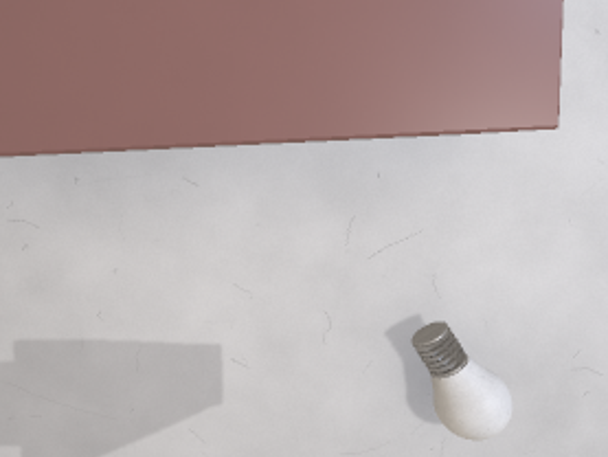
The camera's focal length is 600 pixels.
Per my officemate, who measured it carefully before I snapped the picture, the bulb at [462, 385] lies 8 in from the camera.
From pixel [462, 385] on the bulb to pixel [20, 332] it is 6 in.
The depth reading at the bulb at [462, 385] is 8 in.
